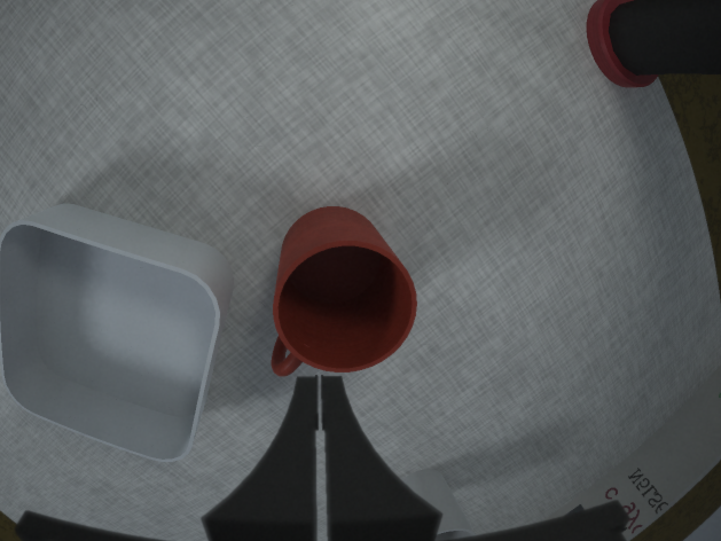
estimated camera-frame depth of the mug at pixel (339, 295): 0.333 meters
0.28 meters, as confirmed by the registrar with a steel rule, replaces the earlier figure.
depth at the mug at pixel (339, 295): 0.28 meters
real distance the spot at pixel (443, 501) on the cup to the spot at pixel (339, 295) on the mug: 0.201 meters
